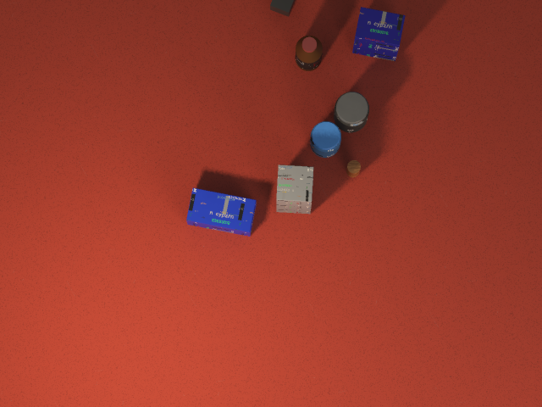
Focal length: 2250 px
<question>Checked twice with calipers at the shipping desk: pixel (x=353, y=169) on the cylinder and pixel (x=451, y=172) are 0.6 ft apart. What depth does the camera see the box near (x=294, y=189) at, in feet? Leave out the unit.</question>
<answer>12.5</answer>
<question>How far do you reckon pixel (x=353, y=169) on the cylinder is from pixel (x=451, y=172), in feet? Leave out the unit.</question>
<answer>0.6</answer>
